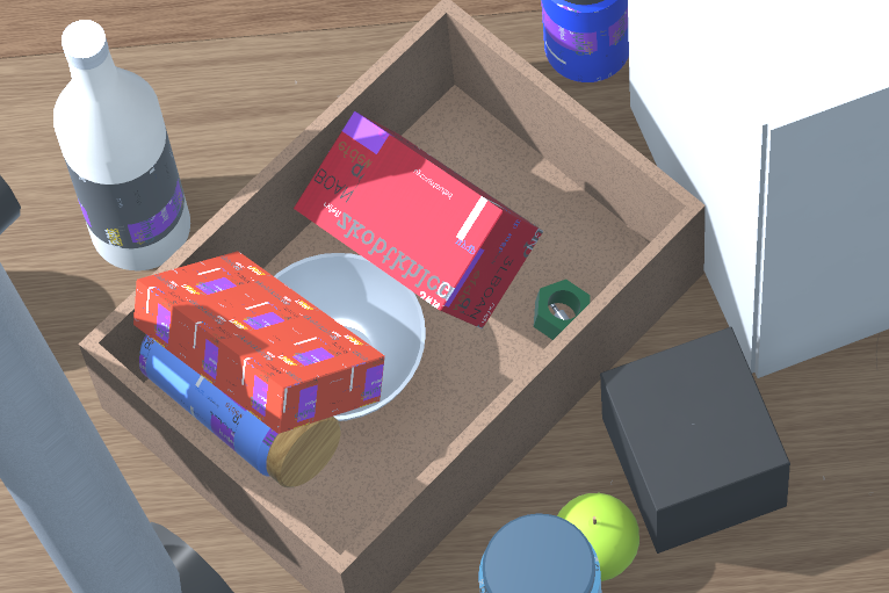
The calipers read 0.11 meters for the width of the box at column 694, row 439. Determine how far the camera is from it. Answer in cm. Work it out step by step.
Real span ~ 11.0 cm (your figure)
Opposite edges: (622, 465), (767, 412)
Span in the image = sqrt((767 - 622)**2 + (465 - 412)**2) = 154 px
Focal length ~ 3650 px
Depth = focal length * real span / span in the image = 3650 * 11.0 / 154 = 260.7 cm
